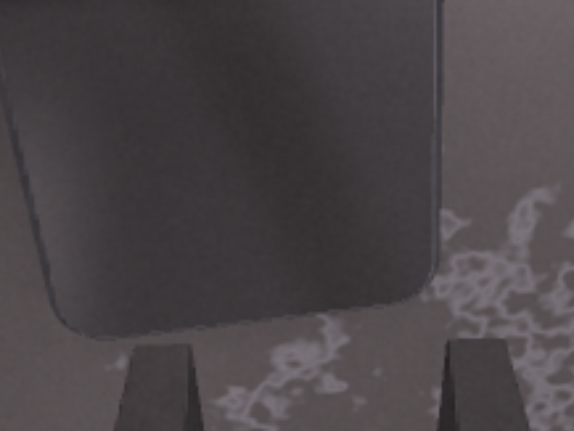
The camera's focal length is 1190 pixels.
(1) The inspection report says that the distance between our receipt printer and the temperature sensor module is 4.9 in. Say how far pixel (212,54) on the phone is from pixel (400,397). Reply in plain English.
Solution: The 3D distance between pixel (212,54) on the phone and pixel (400,397) comes to 3.8 in.
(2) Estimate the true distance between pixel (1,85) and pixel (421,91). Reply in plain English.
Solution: The Euclidean distance from pixel (1,85) to pixel (421,91) measures 2.8 in.
